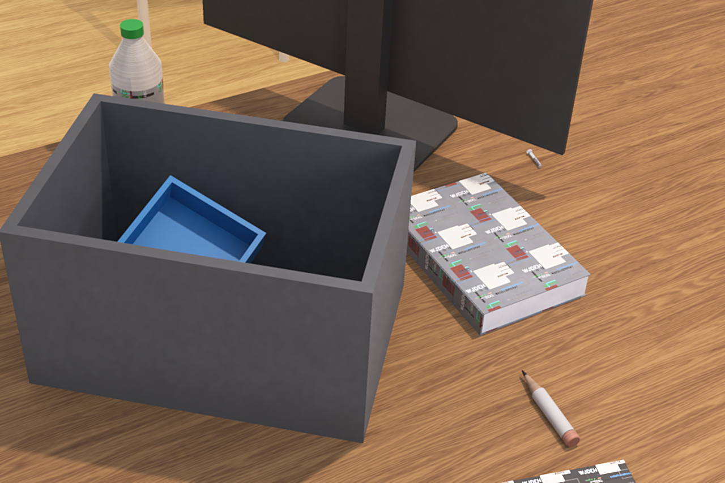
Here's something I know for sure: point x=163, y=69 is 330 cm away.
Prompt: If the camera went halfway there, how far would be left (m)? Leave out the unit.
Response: 1.65

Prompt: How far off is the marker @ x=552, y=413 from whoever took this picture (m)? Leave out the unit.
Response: 1.3

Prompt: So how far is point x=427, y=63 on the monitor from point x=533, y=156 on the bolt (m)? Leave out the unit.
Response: 0.21

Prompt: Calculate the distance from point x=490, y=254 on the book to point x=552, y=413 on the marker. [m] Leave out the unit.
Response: 0.25

